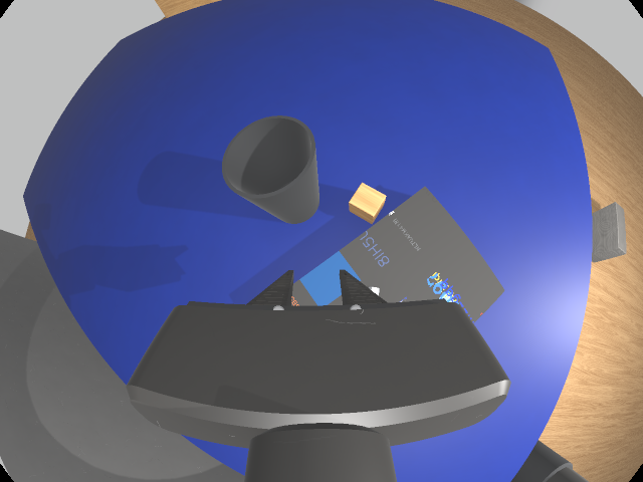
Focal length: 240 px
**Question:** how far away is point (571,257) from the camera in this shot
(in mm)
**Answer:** 203 millimetres

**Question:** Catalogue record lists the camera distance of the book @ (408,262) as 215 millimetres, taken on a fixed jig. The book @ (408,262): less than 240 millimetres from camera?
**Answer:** Yes

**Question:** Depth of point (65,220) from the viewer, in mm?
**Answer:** 364 millimetres

